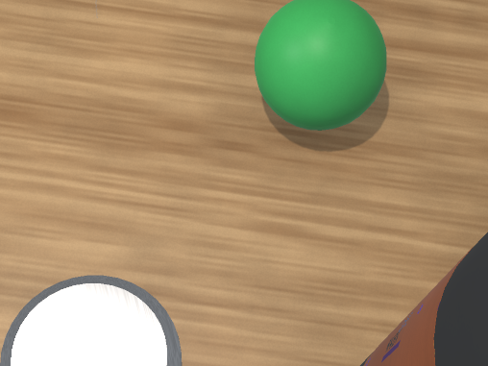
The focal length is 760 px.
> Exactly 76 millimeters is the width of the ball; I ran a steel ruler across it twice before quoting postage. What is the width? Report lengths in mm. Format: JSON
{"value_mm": 76}
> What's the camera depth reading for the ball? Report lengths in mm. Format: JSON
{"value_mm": 419}
